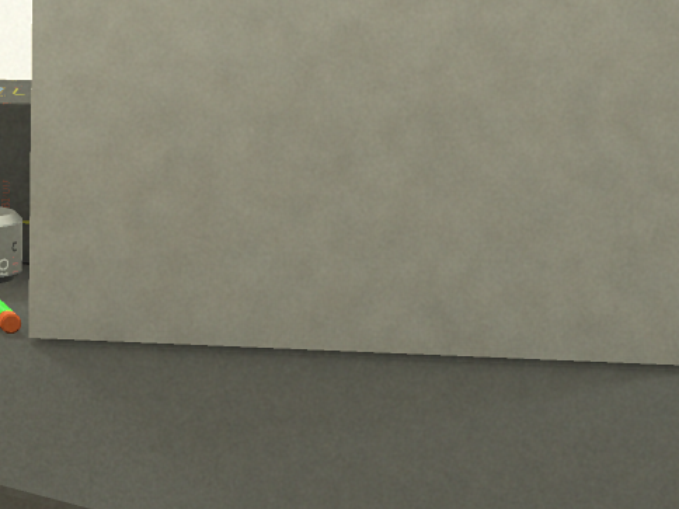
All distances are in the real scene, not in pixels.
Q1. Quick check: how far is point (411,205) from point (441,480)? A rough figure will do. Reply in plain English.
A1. Taking depth into account, point (411,205) and point (441,480) are 11 inches apart.

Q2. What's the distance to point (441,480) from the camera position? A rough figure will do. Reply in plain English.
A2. The z-distance from the camera to point (441,480) is 40 inches.

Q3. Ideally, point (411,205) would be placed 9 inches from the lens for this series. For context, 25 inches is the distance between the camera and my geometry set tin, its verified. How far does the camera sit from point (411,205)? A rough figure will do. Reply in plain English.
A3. The camera is separated from point (411,205) by 51 inches.

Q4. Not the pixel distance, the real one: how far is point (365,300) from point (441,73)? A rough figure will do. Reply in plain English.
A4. The segment joining point (365,300) and point (441,73) has a length of 4 inches.

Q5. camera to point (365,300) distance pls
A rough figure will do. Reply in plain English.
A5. In camera coordinates, point (365,300) has a depth of 51 inches.

